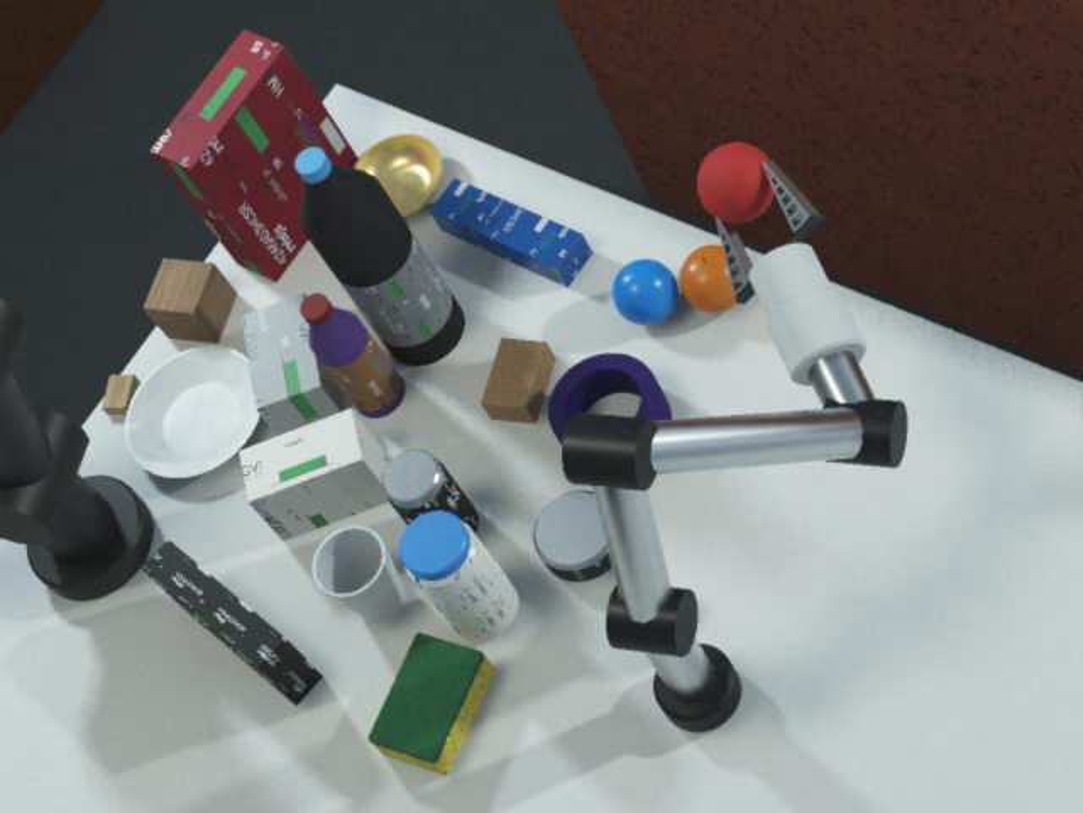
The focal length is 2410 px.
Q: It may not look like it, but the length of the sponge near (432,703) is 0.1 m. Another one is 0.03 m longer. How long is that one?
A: 0.13 m.
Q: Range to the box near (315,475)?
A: 1.98 m.
